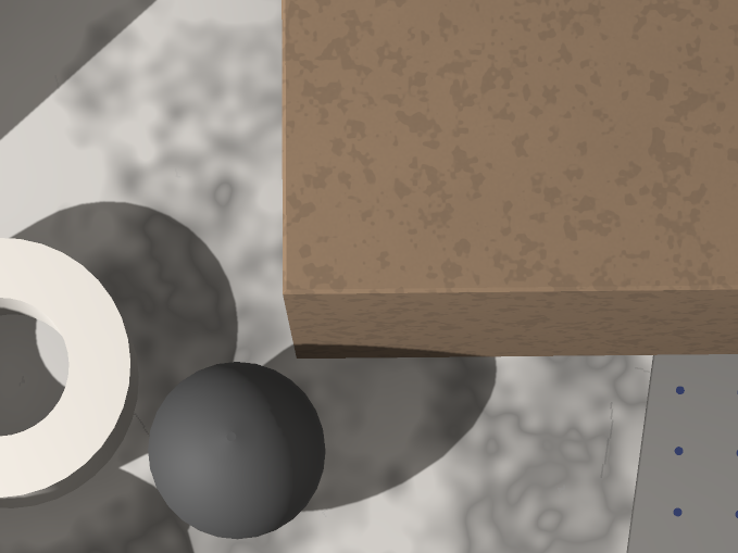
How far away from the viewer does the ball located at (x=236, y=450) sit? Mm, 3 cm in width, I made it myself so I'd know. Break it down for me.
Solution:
Physical span = 3.0 cm (your figure)
Edge pixels: (174, 512), (299, 388)
Span in the image = sqrt((299 - 174)**2 + (512 - 388)**2) = 176 px
Focal length ~ 2600 px
Distance = focal length * physical span / span in the image = 2600 * 3.0 / 176 = 44.3 cm
